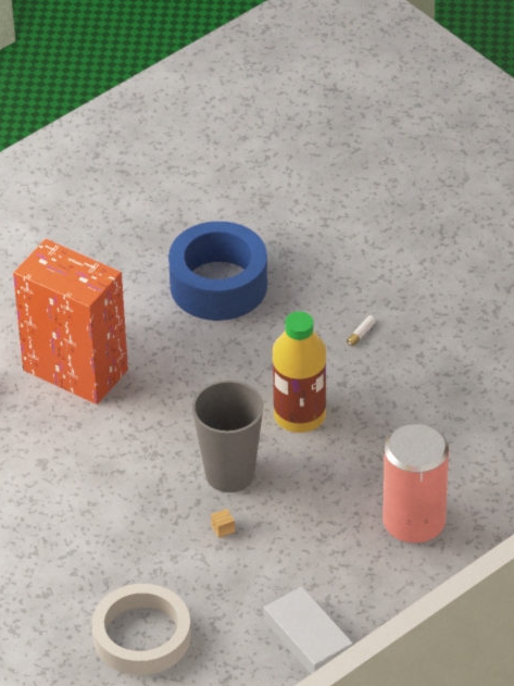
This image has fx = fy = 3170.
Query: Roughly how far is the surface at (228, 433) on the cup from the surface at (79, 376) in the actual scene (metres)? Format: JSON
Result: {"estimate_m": 0.23}
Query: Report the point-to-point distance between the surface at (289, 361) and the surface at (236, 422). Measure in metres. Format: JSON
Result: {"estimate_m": 0.09}
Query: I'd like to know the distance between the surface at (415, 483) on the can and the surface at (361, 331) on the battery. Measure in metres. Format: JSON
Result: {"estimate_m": 0.32}
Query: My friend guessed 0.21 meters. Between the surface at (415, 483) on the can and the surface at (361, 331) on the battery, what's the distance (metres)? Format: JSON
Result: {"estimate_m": 0.32}
